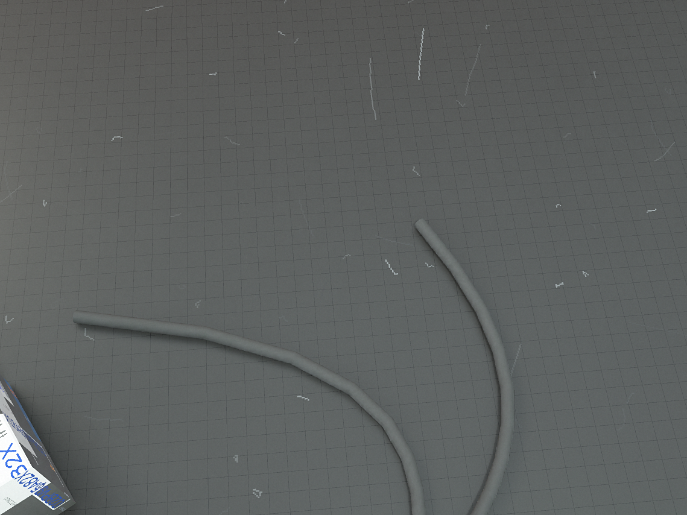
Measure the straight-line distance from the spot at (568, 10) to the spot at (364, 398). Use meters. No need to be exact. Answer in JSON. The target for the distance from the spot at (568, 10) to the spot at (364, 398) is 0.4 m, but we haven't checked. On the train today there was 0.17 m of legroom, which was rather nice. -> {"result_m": 0.29}
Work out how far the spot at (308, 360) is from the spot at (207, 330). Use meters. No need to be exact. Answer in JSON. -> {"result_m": 0.05}
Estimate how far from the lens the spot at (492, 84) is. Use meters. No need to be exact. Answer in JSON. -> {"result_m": 0.51}
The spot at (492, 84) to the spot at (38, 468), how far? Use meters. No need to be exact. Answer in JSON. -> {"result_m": 0.32}
